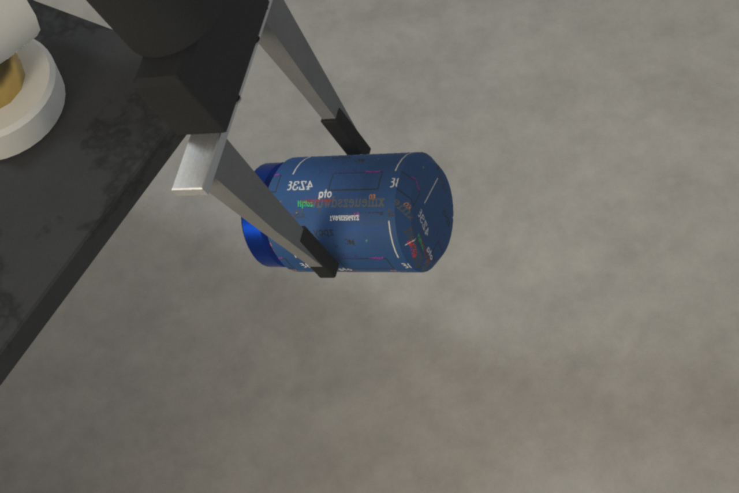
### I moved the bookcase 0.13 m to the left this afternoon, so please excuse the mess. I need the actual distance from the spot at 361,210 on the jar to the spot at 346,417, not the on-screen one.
1.082 m

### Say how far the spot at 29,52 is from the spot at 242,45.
0.598 m

